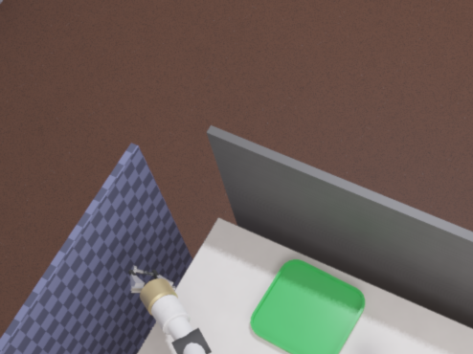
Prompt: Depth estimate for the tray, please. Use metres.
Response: 1.97 meters

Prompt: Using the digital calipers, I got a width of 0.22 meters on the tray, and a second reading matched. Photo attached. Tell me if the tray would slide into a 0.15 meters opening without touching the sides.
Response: Nope

